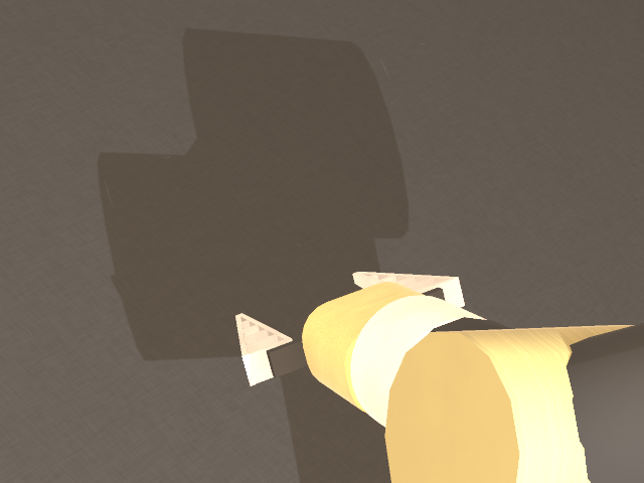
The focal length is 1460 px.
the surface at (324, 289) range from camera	41.1 in.
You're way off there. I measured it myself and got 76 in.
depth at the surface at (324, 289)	76 in.
